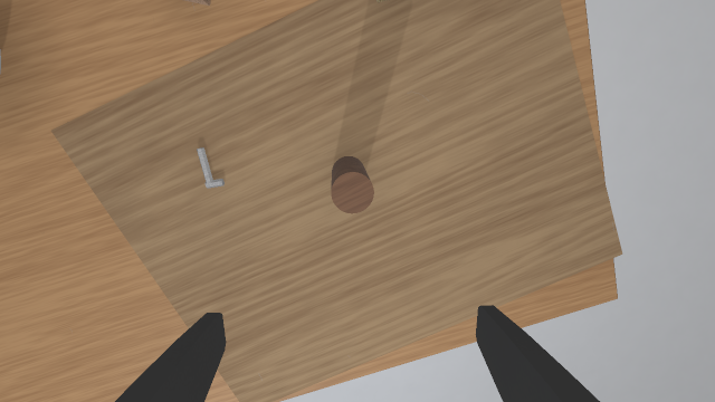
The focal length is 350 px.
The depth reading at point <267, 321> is 33.9 centimetres.
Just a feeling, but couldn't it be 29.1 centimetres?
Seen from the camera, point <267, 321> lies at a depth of 33.9 centimetres.
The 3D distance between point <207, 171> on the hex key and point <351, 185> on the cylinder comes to 13.4 centimetres.
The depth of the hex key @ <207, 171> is 29.2 centimetres.
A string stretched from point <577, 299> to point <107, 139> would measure 45.4 centimetres.
